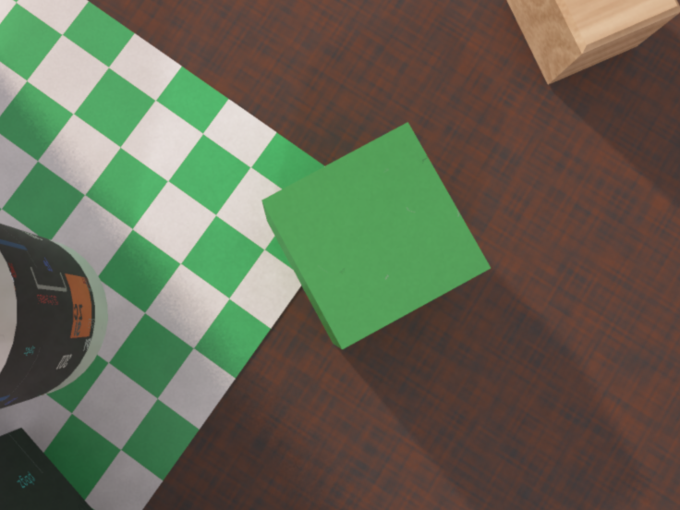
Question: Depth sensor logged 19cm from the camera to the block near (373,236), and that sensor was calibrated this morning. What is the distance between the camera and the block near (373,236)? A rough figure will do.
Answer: 19cm

